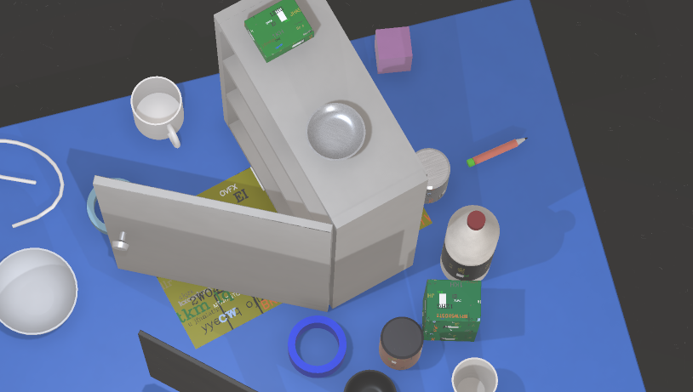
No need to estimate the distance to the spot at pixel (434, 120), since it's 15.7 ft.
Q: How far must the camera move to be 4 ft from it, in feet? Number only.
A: 11.7
